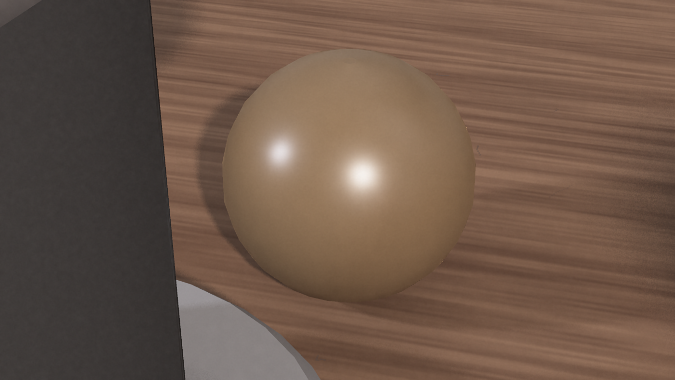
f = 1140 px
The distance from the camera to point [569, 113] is 40.2 cm.
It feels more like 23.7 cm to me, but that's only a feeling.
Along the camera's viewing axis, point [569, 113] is 40.2 cm out.
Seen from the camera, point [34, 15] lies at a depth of 13.4 cm.
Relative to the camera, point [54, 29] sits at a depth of 13.7 cm.
